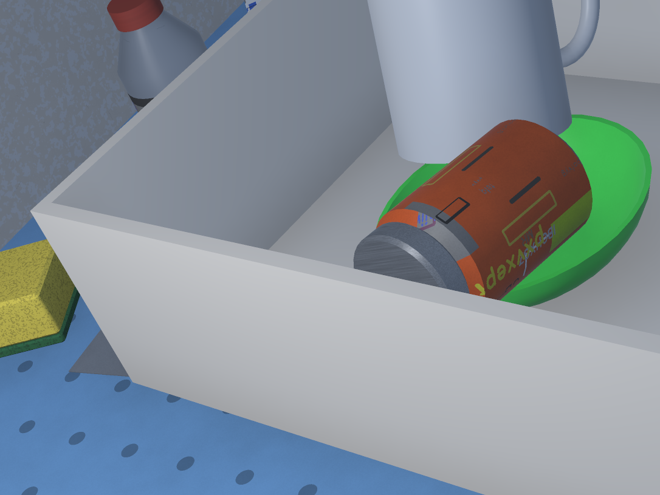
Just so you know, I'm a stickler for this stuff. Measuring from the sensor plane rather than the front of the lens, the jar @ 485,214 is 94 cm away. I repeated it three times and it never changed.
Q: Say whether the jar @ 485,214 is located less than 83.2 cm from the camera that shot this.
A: No
